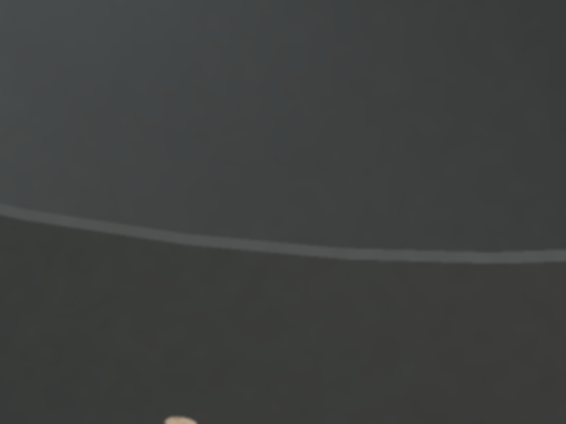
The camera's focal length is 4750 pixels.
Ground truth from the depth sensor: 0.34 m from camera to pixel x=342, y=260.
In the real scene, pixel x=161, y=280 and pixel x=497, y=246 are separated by 0.11 m, point to point.
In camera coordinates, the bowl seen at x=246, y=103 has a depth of 0.46 m.
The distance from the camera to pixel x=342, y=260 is 0.34 m.
